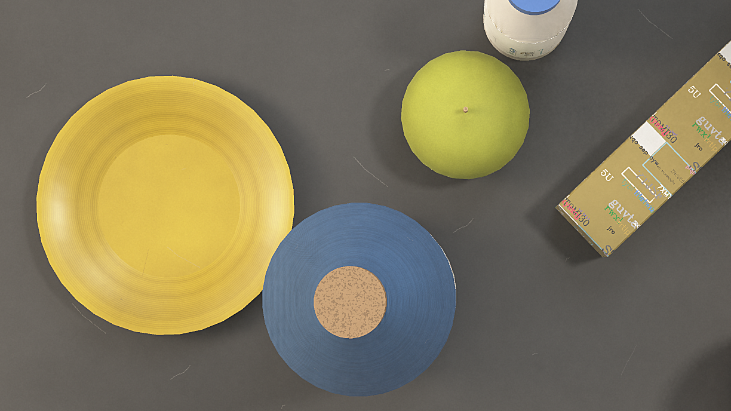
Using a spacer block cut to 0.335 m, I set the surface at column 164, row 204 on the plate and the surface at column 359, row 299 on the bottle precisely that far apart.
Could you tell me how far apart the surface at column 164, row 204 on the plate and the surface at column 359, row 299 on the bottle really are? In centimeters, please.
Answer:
33.5 cm
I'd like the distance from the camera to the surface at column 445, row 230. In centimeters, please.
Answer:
116.4 cm
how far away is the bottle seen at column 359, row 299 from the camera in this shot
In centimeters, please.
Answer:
85.4 cm
